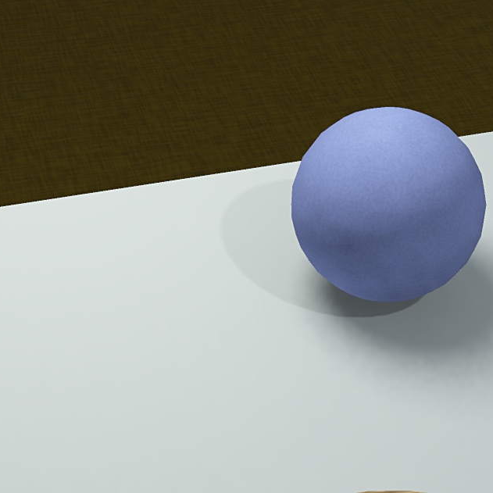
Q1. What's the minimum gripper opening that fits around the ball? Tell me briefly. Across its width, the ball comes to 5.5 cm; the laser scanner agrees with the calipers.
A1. 5.5 cm wide.

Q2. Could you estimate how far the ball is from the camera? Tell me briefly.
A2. 43.1 cm from the camera.

